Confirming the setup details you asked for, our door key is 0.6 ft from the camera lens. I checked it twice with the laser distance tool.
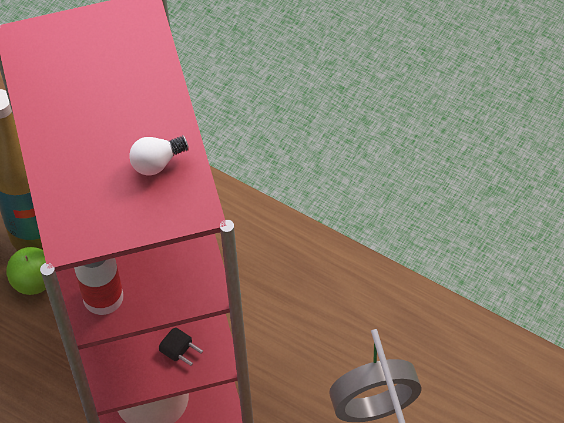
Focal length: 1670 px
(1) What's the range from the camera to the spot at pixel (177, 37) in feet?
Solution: 10.6 ft.
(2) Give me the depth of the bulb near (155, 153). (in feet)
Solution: 5.3 ft.
